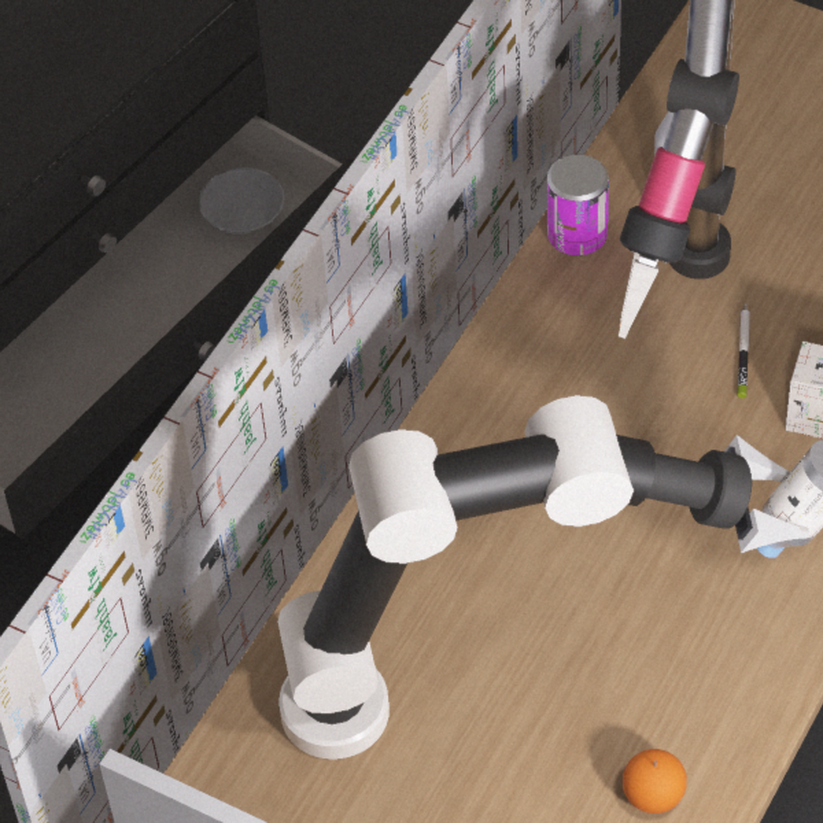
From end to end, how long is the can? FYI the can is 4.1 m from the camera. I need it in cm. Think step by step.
Depth = 410.0 cm (from the question)
Edges: (578, 155), (578, 255)
Apparent size = 255 - 155 = 100 px
Focal length ≈ 2830 px
Physical size = depth × apparent size / focal length = 410.0 × 100 / 2830 = 14.5 cm
